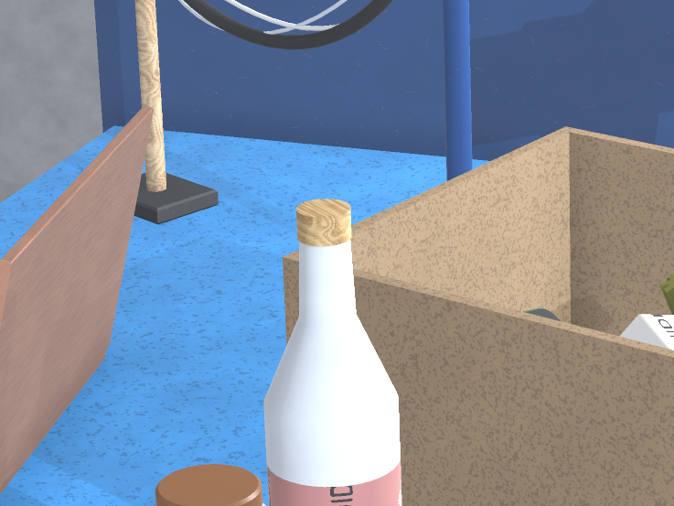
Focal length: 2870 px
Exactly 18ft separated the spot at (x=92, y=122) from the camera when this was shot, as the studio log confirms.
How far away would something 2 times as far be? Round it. 36ft.
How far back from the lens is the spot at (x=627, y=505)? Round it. Approx. 6ft.
